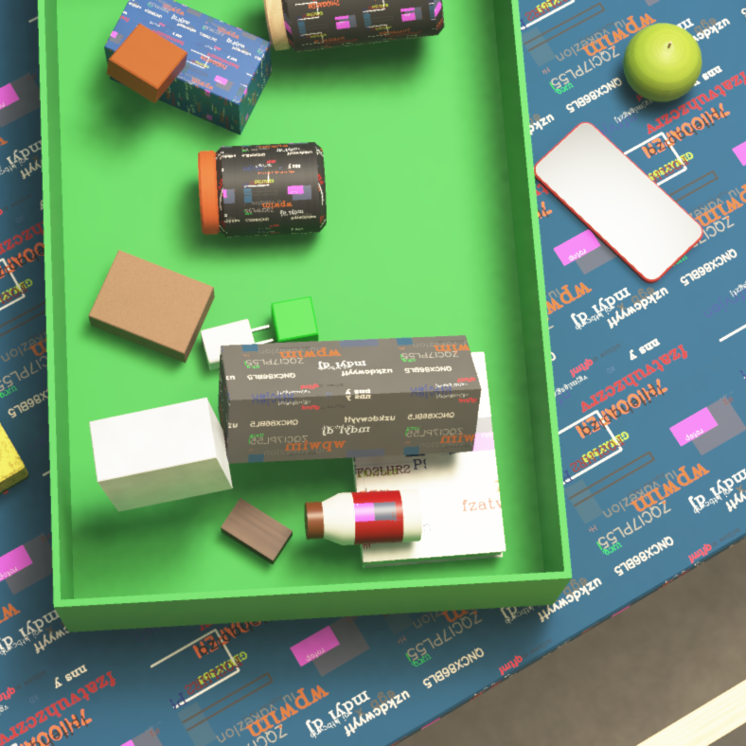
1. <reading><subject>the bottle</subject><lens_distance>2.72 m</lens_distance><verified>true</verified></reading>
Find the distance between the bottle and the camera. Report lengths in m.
2.72 m.
